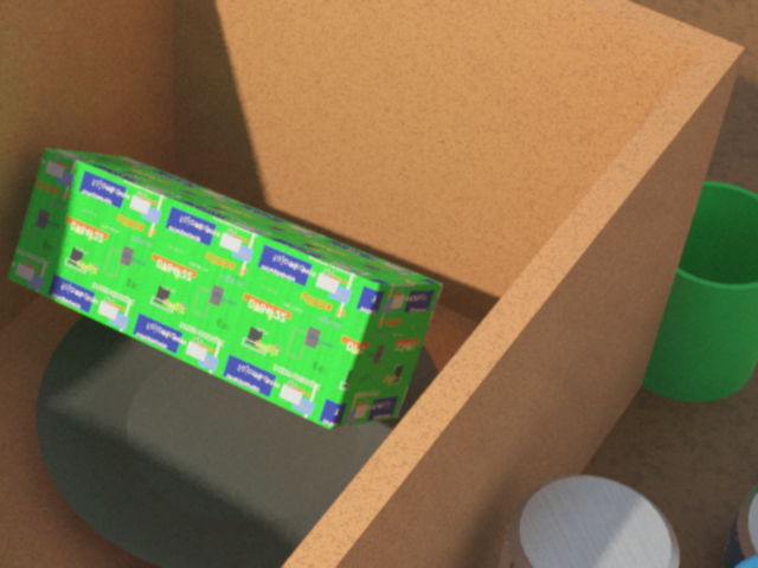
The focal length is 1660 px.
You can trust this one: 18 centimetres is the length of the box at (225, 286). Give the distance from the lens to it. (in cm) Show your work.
Physical size = 18.0 cm (as stated)
Edges: (27, 212), (414, 367)
Size in pixels = √((414 − 27)² + (367 − 212)²) = 417 px
Depth = focal length × physical size ÷ size in pixels = 1660 × 18.0 ÷ 417 = 71.7 cm
